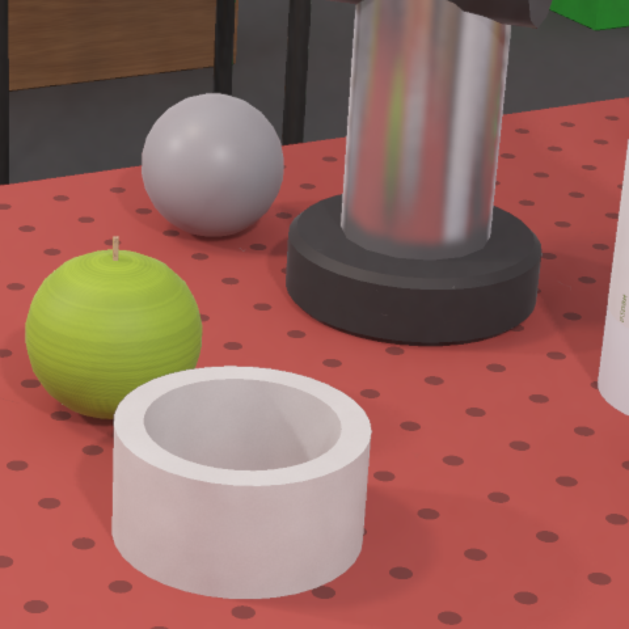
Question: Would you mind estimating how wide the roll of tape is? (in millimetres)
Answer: 96

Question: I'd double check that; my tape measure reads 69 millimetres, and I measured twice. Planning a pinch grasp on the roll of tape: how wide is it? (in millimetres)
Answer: 69

